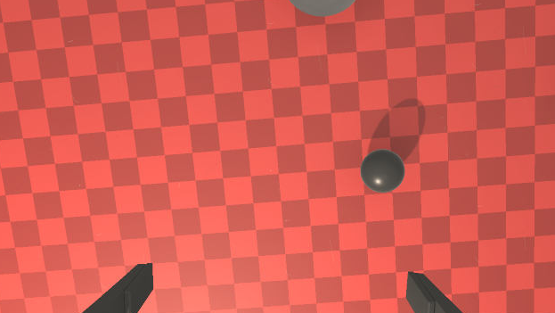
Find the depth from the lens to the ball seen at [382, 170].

around 35.2 centimeters

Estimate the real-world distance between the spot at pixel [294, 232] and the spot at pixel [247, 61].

around 17.2 centimeters

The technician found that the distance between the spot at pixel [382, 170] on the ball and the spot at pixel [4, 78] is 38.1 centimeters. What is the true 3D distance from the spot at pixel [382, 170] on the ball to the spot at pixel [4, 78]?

38.1 centimeters

